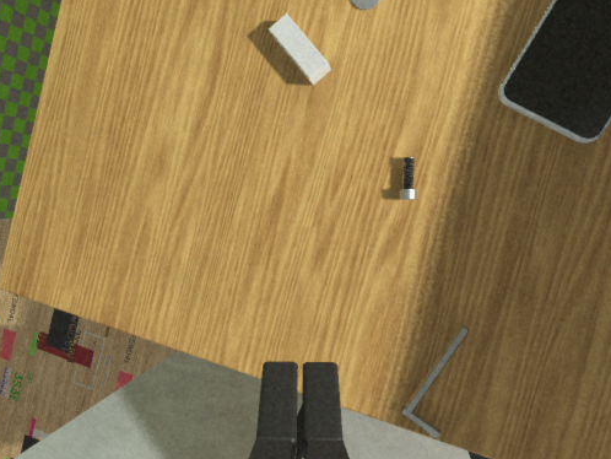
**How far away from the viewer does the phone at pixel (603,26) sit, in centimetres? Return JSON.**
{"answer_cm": 28.7}

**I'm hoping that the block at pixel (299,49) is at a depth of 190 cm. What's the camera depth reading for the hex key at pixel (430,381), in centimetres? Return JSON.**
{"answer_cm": 31.7}

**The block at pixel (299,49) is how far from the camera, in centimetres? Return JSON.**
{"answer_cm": 31.5}

